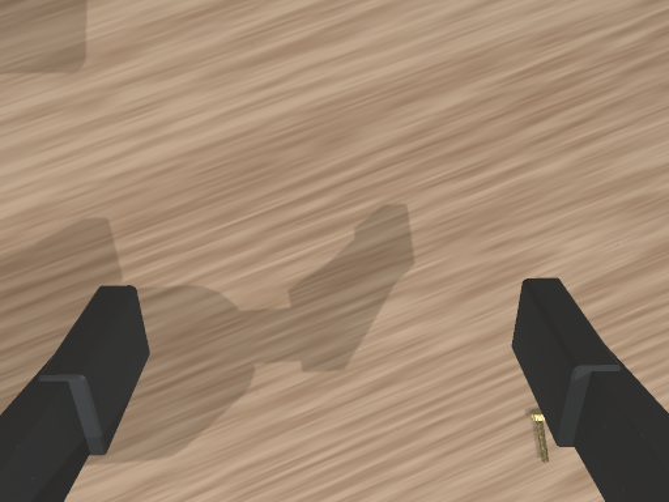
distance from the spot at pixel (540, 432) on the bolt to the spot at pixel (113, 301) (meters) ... 0.181
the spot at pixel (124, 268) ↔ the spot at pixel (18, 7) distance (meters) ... 0.1
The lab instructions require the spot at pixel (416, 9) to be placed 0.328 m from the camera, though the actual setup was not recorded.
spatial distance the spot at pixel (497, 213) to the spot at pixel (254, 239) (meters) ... 0.099
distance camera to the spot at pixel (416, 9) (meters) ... 0.221
